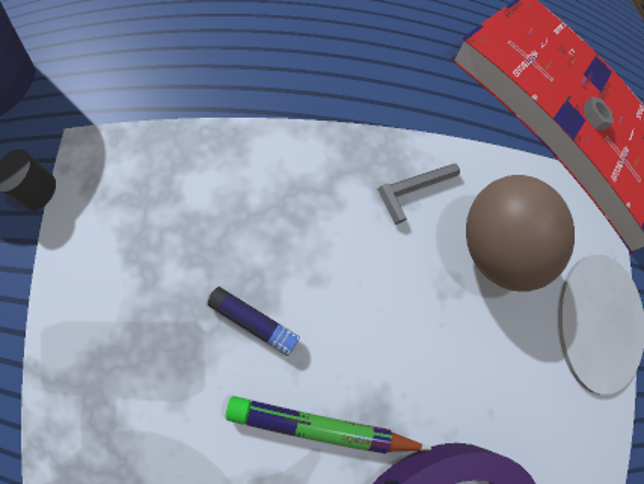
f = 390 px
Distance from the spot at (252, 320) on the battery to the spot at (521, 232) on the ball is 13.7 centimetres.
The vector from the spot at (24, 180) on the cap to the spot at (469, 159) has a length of 27.2 centimetres.
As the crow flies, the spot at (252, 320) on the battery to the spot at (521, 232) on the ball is 13.7 centimetres.
